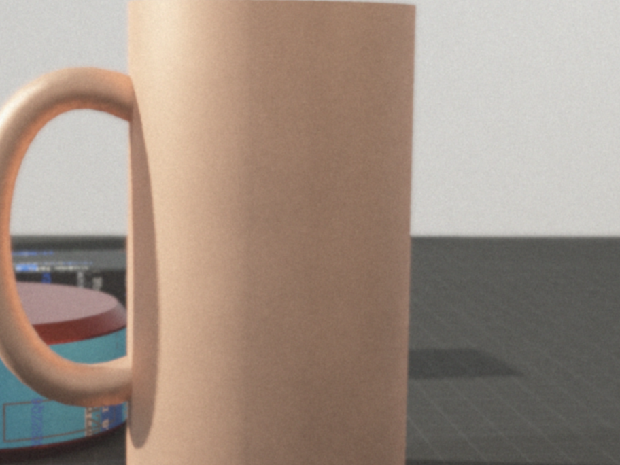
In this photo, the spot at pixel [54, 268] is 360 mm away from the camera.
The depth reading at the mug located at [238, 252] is 248 mm.
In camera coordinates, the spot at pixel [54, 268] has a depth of 360 mm.
